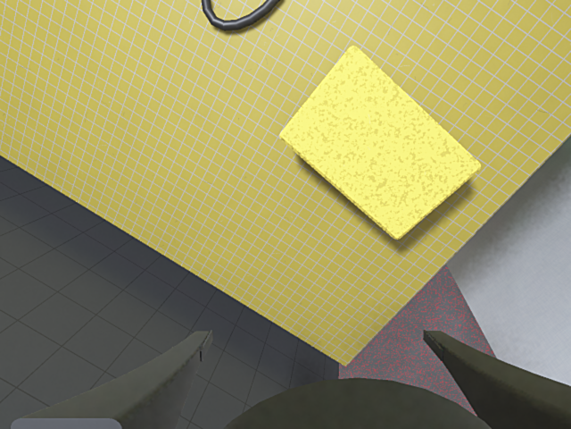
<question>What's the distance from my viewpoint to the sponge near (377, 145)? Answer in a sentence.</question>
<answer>The camera is separated from the sponge near (377, 145) by 18.3 cm.</answer>
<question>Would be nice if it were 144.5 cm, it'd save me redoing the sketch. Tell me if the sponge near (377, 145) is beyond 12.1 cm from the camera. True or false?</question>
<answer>true</answer>
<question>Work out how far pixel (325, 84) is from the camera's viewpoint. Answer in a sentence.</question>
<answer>The range from the camera to pixel (325, 84) is 17.7 cm.</answer>
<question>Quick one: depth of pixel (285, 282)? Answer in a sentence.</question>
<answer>Seen from the camera, pixel (285, 282) lies at a depth of 26.8 cm.</answer>
